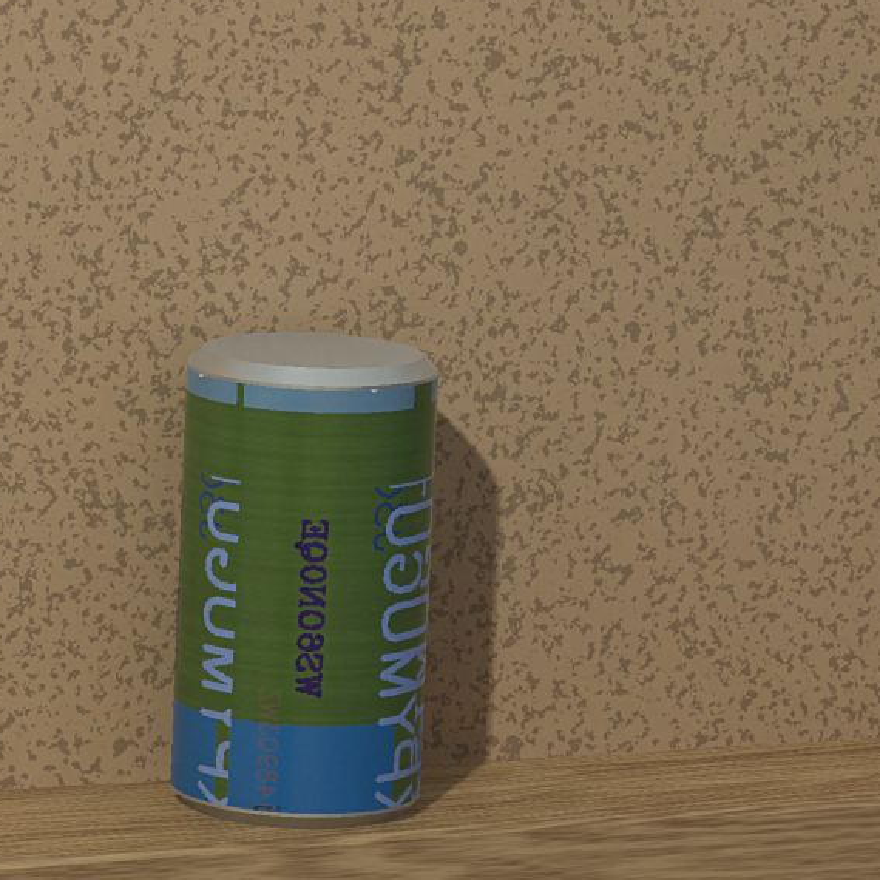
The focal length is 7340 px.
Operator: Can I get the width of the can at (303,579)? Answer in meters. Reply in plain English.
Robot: Width-wise, the can at (303,579) comes in at 0.07 m.
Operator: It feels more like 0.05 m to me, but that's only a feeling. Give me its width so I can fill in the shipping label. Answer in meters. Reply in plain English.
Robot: For the can at (303,579), the width is 0.07 m.
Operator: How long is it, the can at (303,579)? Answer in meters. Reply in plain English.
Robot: The overall length of the can at (303,579) works out to 0.13 m.
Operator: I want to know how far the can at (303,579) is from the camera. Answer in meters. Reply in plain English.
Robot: The can at (303,579) has a depth from the camera of 1.9 m.
